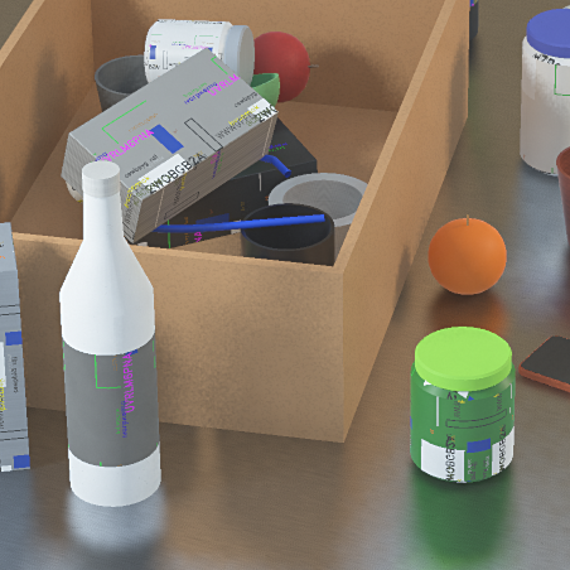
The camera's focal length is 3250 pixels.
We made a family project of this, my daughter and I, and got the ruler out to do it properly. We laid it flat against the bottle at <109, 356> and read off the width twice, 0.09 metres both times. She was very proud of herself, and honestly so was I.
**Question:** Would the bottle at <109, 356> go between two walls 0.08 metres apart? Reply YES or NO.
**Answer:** NO.

